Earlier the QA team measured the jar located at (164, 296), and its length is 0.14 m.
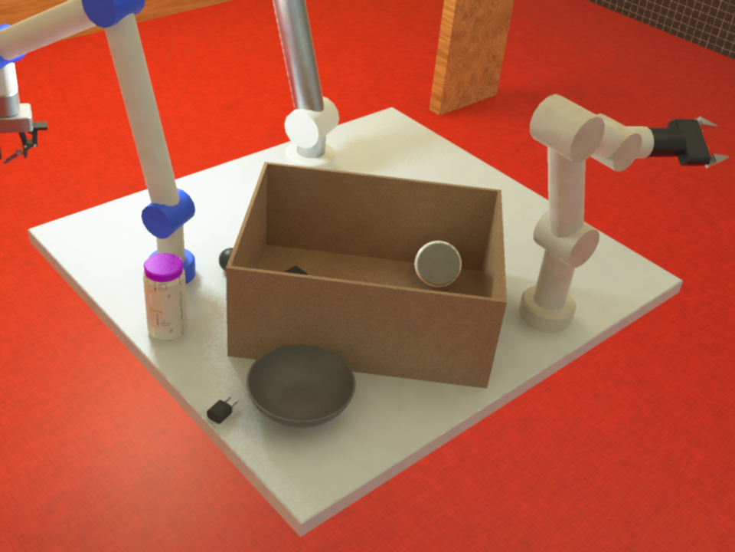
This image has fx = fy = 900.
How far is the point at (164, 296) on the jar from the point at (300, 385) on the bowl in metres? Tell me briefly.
0.25 m
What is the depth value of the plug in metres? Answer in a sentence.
The depth is 1.3 m.
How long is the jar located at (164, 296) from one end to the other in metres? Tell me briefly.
0.14 m.
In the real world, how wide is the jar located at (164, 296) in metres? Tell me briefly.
0.06 m
